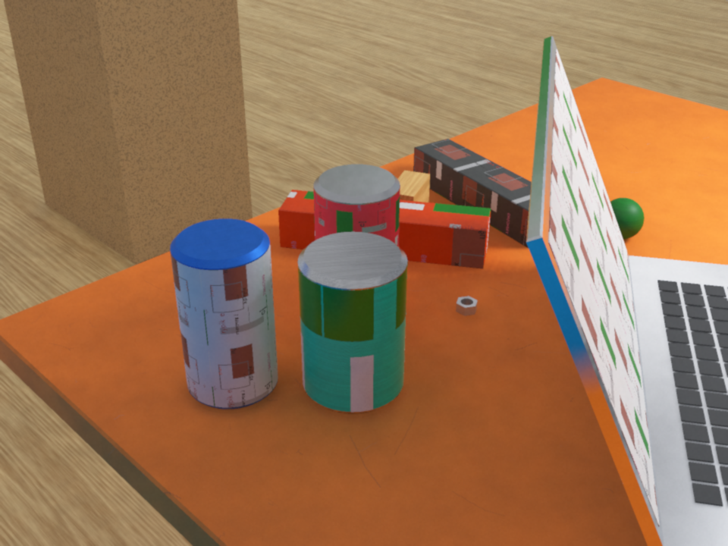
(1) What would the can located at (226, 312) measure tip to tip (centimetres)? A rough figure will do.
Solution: 13 centimeters.
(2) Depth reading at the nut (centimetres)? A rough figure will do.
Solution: 72 centimeters.
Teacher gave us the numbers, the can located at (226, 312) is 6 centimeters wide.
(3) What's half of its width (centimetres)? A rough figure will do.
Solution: 3 centimeters.
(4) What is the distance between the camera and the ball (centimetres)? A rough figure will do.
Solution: 76 centimeters.
